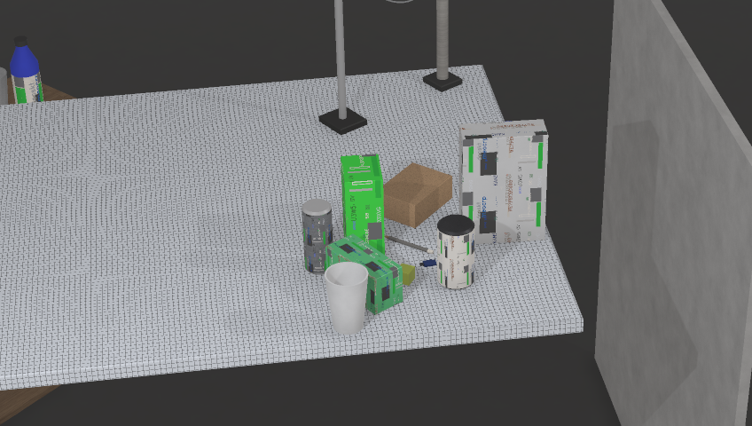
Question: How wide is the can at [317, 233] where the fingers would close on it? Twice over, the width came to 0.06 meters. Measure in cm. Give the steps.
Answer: True span ≈ 6.0 cm (from the question)
No estimate is needed, so the answer is 6.0 cm.
